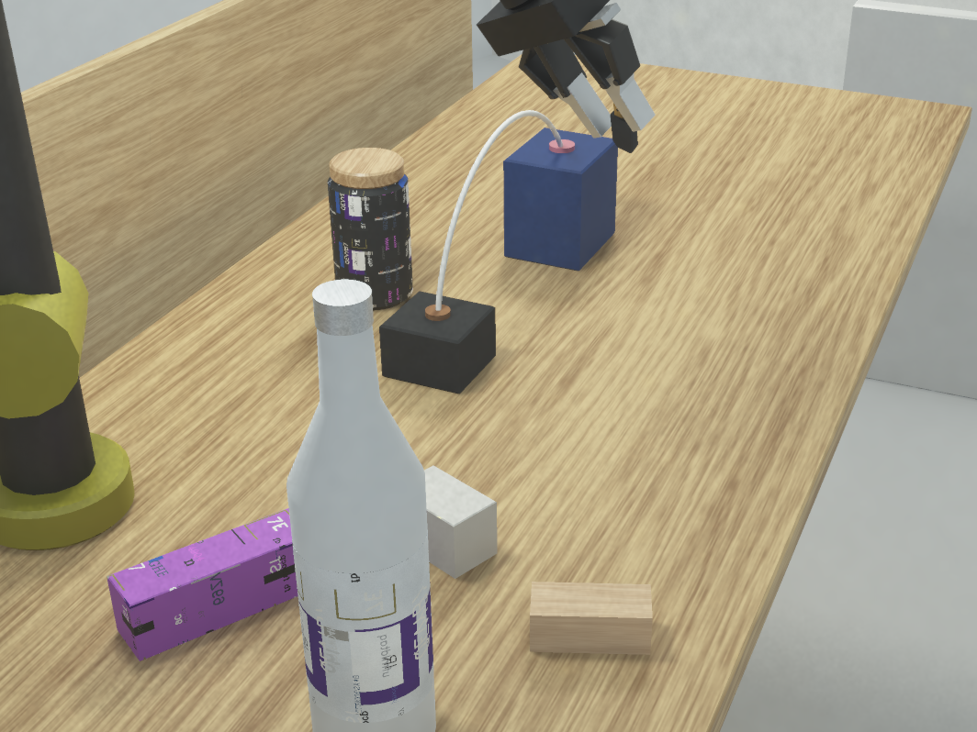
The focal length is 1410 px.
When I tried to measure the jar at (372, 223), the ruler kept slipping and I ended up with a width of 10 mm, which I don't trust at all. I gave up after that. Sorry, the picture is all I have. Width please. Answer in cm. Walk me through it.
Depth ≈ 131.3 cm
Edge pixels: (331, 230), (409, 227)
Apparent span = sqrt((409 - 331)^2 + (230 - 227)^2) = 78 px
Actual span = depth * apparent span / focal length = 131.3 * 78 / 1410 = 7.3 cm
